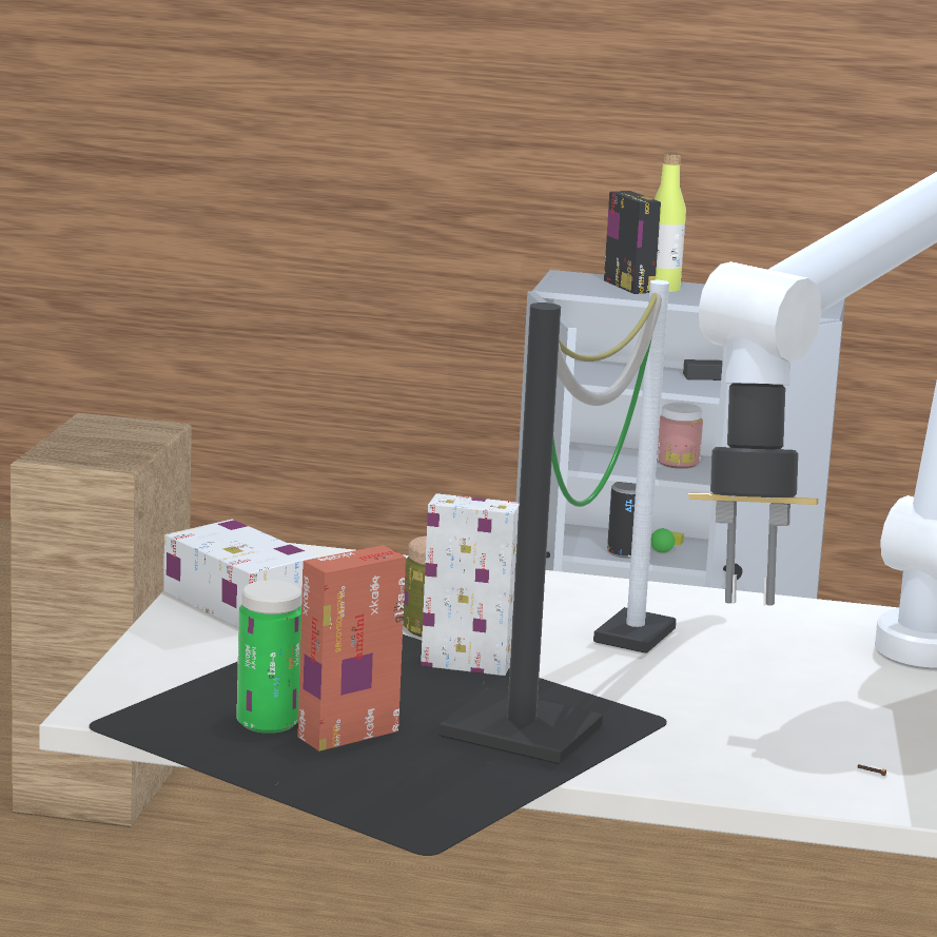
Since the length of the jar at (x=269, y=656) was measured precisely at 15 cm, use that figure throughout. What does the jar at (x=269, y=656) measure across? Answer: 6 cm
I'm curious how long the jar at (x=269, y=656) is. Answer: 15 cm
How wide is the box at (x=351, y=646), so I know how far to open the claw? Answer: 10 cm
